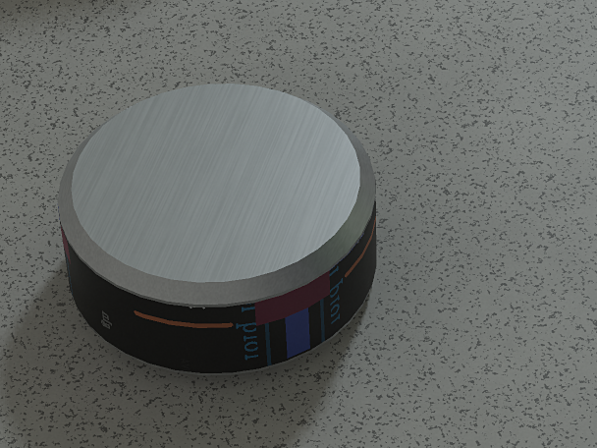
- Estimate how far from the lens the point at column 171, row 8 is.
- 71.2 cm
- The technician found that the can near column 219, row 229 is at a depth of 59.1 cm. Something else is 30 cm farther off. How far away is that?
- 89.1 cm
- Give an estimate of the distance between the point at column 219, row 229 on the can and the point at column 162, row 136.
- 4 cm
